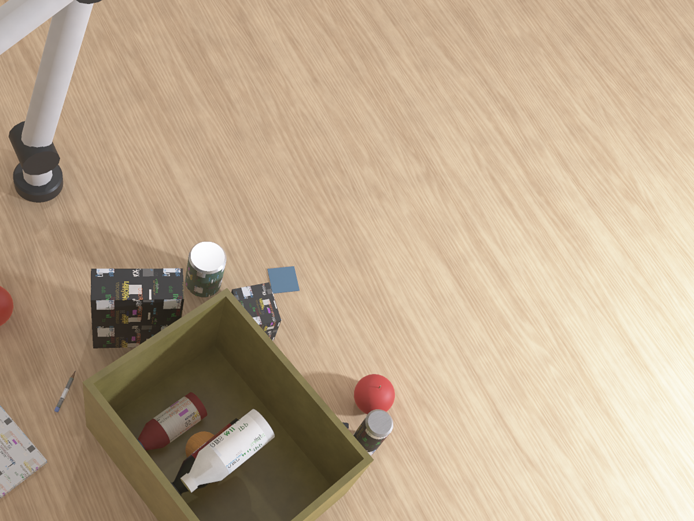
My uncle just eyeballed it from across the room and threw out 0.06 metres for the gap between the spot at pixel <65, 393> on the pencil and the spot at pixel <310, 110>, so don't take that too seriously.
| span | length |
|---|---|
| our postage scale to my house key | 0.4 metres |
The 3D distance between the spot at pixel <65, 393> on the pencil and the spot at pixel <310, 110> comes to 0.88 metres.
